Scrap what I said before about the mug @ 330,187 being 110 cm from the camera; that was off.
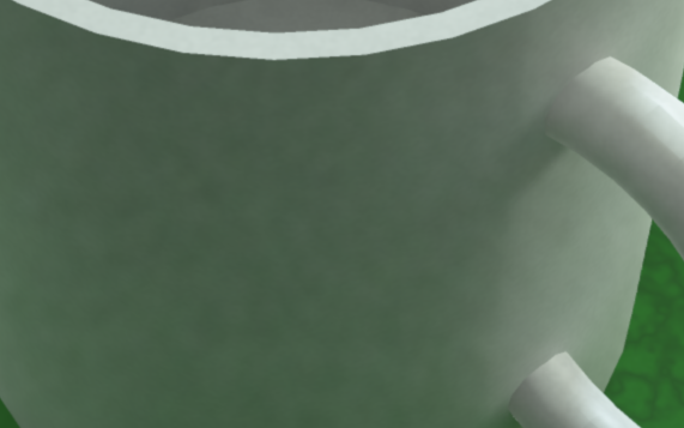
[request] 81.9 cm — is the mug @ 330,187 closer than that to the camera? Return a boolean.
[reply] true
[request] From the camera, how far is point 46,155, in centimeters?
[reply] 20.5
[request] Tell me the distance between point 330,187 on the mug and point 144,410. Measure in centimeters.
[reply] 5.3
